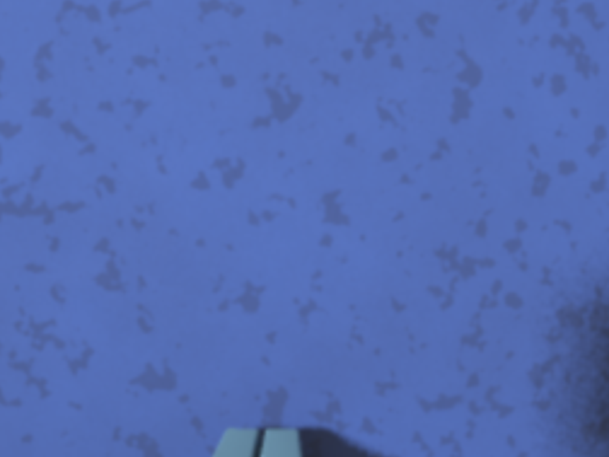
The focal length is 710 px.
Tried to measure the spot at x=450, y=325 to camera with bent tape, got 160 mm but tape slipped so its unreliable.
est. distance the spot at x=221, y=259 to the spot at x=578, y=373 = 70 mm
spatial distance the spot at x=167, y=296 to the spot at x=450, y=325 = 49 mm
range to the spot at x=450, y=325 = 124 mm
